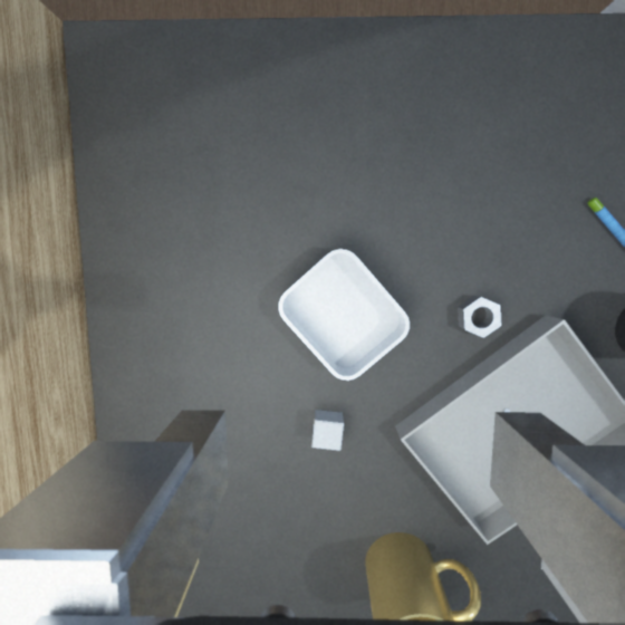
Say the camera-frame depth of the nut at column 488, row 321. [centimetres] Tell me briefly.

Close to 43.1 cm.

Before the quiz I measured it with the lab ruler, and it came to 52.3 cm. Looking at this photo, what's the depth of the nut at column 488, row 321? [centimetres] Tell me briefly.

From what you told me, 52.3 cm.

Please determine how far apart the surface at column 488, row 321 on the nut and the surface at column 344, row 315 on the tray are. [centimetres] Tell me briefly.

I get 19.3 cm.

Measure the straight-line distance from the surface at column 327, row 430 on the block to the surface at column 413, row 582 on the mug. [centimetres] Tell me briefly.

I get 21.7 cm.

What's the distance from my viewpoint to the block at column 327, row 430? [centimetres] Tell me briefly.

It's 52.4 cm away.

